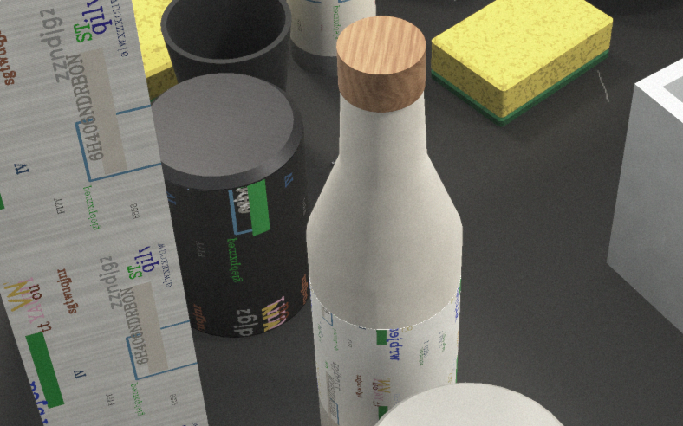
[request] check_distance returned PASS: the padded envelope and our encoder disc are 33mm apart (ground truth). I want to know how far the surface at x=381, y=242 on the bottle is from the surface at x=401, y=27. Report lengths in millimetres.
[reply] 81
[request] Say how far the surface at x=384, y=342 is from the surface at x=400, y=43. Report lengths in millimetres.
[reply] 128
